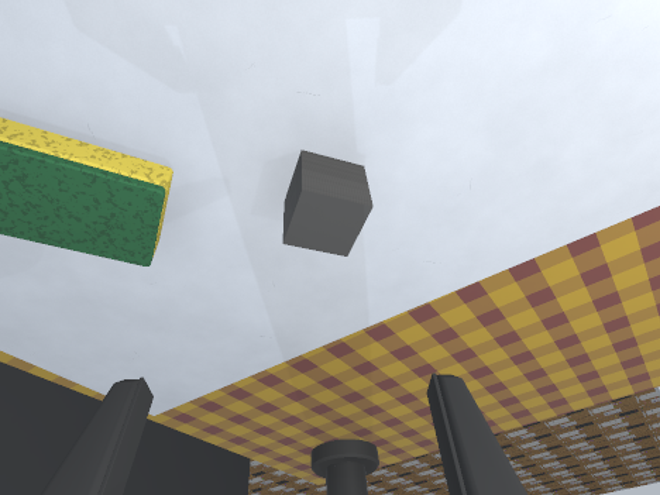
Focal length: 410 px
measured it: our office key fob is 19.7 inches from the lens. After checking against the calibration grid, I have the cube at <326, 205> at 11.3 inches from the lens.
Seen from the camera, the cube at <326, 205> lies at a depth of 11.3 inches.
